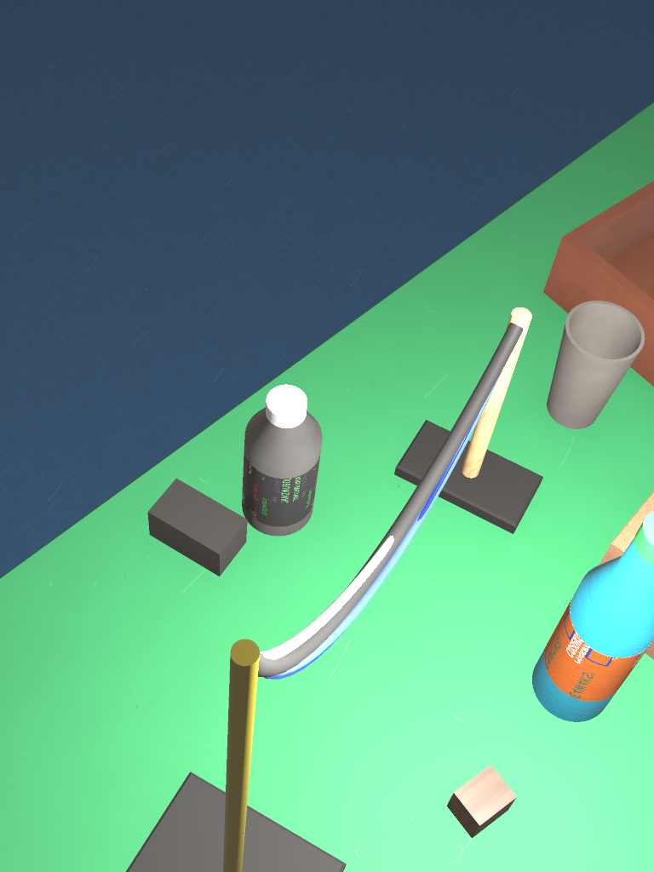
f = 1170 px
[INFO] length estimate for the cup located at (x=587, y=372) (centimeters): 11.6
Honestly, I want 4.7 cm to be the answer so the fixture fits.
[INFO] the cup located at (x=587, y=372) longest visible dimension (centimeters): 11.6
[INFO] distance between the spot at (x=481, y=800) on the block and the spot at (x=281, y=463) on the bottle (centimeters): 27.6
